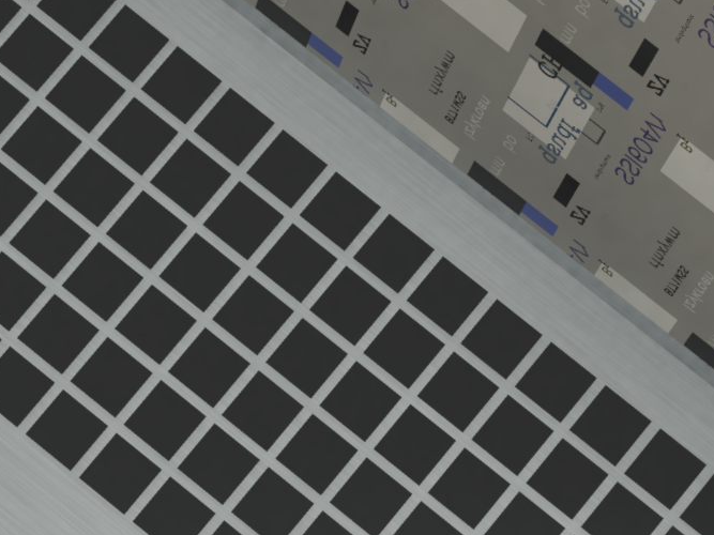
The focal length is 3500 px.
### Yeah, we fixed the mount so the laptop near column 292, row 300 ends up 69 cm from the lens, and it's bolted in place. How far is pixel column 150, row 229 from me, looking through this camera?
Depth: 69.2 cm.

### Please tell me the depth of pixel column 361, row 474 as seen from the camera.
68.2 cm.

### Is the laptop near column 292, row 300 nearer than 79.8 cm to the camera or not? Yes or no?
yes

